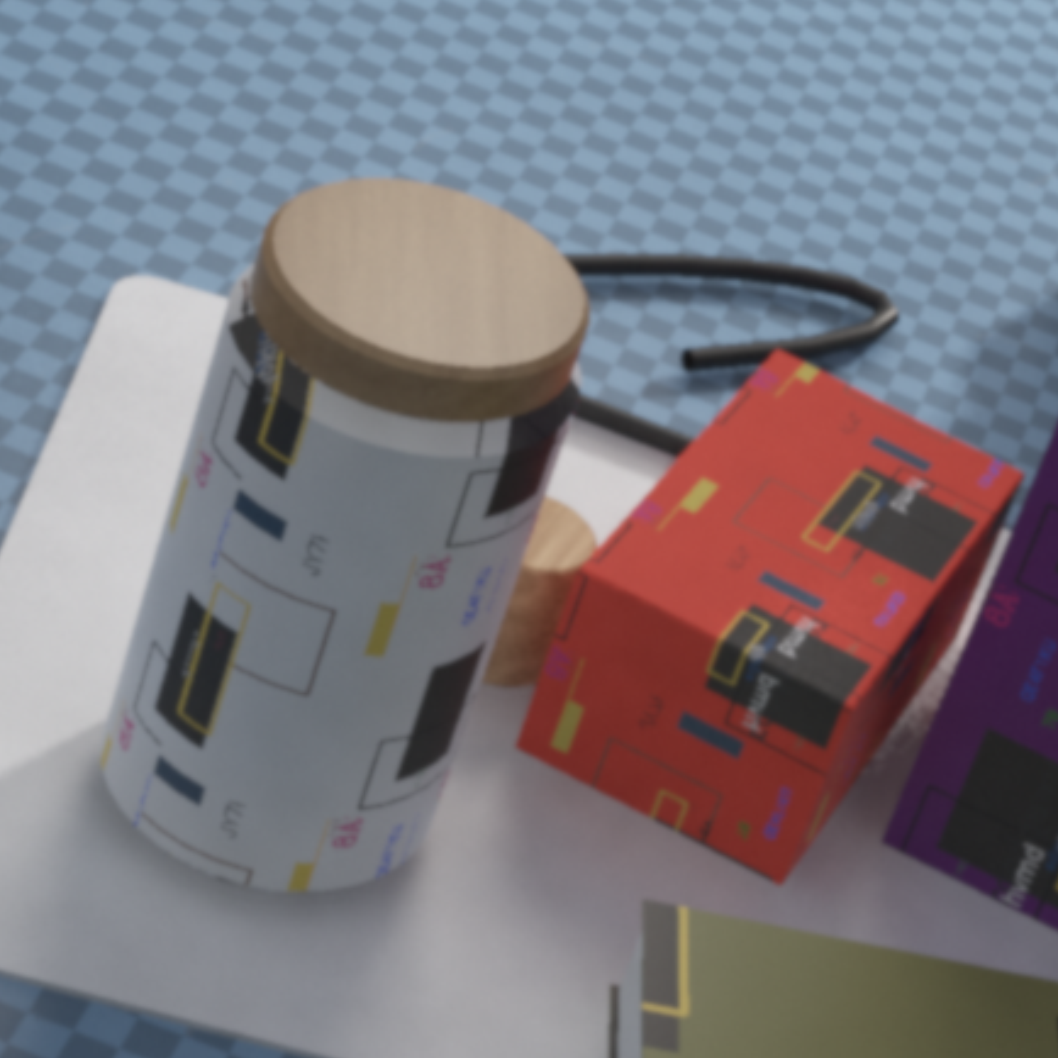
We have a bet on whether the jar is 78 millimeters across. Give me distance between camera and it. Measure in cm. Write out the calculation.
Real span ≈ 7.5 cm
Endpoints: (175, 480), (511, 592)
Apparent span = √((511 - 175)² + (592 - 480)²) = 354 px
Focal length ≈ 4040 px
Distance from the camera = focal length · real span / apparent span = 4040 · 7.5 / 354 = 85.6 cm
